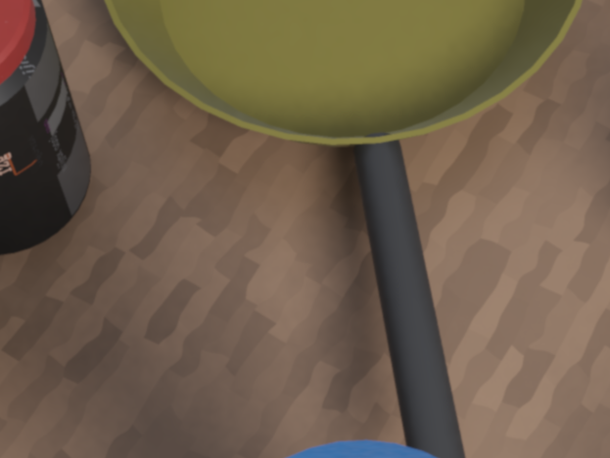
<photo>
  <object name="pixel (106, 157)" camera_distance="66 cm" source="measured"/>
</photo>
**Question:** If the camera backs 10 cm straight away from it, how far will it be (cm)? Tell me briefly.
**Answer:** It works out to 76 cm.

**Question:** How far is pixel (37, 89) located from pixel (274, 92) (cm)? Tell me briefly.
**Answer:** 14.8 cm

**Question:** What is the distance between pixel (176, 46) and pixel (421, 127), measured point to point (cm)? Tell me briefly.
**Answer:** I get 13.3 cm.

